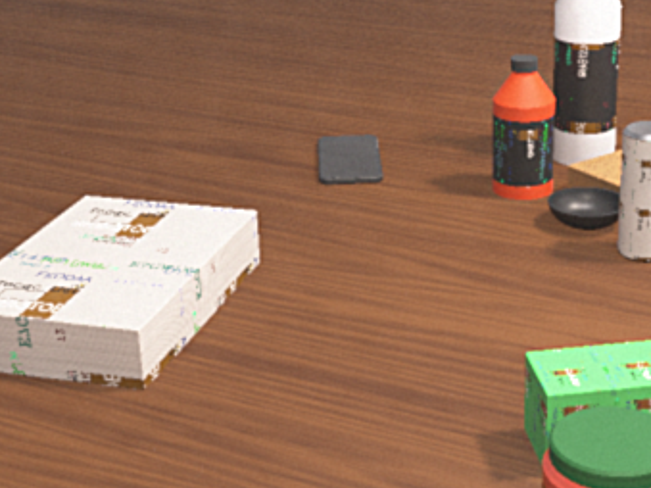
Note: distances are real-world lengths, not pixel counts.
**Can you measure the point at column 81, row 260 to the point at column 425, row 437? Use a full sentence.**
A straight line from the point at column 81, row 260 to the point at column 425, row 437 would be 38.9 centimeters long.

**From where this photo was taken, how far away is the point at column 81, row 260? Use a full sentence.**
The distance from the camera to the point at column 81, row 260 is 127.5 centimeters.

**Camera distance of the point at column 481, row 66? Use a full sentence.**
The z-distance from the camera to the point at column 481, row 66 is 201.9 centimeters.

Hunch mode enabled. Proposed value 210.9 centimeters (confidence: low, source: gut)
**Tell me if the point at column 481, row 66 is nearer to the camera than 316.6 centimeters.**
Yep.

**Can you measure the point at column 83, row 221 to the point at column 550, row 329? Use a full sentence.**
Going straight from the point at column 83, row 221 to the point at column 550, row 329 covers 46.9 centimeters.

